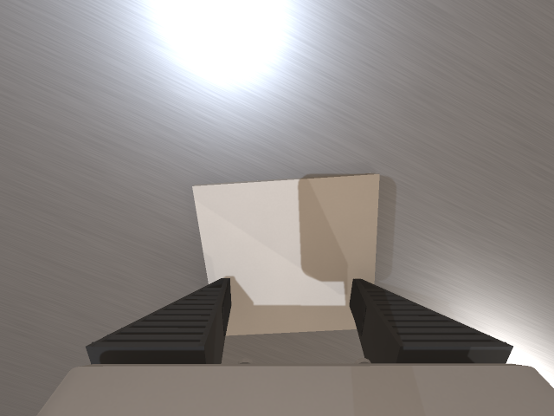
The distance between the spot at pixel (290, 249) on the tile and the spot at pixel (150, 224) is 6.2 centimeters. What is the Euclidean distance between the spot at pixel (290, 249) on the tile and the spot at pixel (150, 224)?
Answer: 6.2 centimeters
